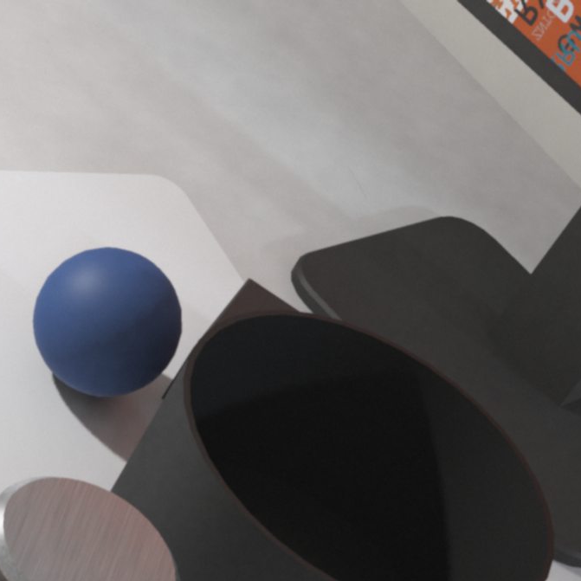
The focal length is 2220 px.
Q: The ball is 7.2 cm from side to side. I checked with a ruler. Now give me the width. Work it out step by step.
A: Physical size = 7.2 cm (as stated)
So the width is 7.2 cm.
